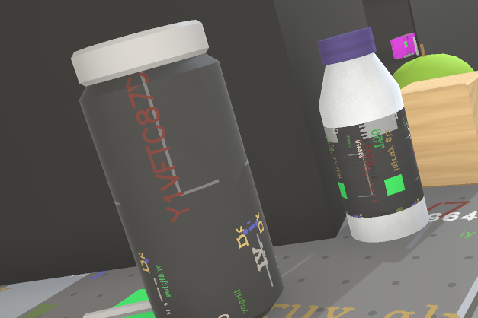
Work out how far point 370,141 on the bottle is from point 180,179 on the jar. 11 centimeters
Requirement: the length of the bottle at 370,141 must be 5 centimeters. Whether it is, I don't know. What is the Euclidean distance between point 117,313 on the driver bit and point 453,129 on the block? 23 centimeters
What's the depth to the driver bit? 32 centimeters
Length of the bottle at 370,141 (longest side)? 11 centimeters
